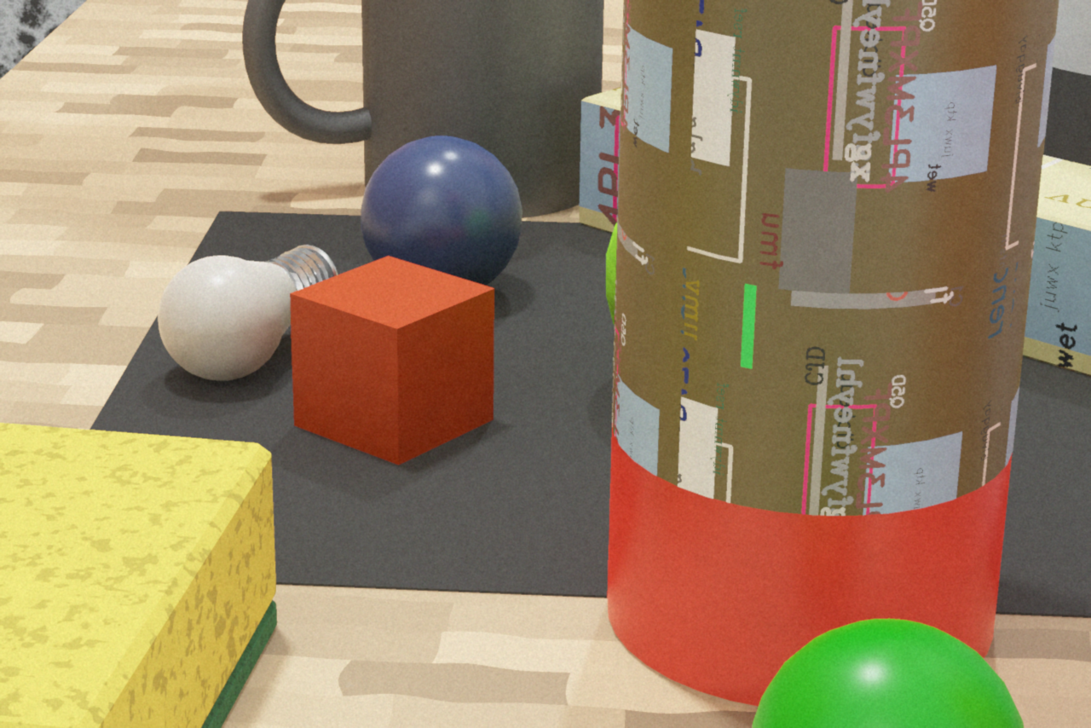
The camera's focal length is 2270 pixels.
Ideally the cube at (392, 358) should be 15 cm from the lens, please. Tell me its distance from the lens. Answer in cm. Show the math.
Actual size ≈ 4.6 cm
Opposite edges: (292, 360), (493, 360)
Apparent size = 493 - 292 = 201 px
Depth = focal length × actual size / apparent size = 2270 × 4.6 / 201 = 52.0 cm
